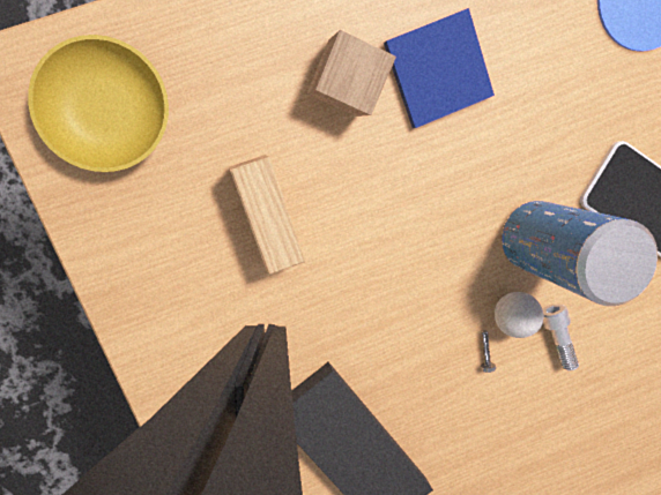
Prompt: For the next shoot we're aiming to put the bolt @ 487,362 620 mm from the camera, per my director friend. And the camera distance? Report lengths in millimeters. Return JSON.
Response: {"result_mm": 532}

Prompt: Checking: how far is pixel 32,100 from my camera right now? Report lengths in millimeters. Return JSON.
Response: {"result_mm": 398}

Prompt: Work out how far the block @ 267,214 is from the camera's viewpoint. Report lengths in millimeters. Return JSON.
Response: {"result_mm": 428}

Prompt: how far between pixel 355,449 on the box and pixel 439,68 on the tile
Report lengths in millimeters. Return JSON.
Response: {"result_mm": 345}

